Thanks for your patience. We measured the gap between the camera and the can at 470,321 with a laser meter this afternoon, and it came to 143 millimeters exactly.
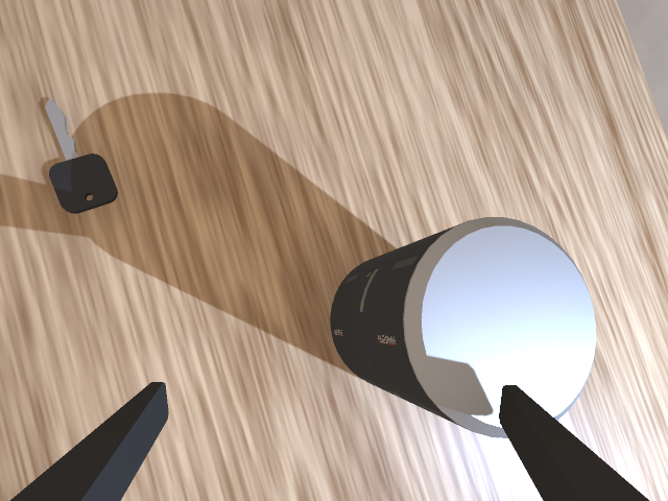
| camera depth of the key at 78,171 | 223 millimeters. |
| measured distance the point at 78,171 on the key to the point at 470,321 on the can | 206 millimeters. |
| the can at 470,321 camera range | 143 millimeters. |
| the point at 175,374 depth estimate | 224 millimeters. |
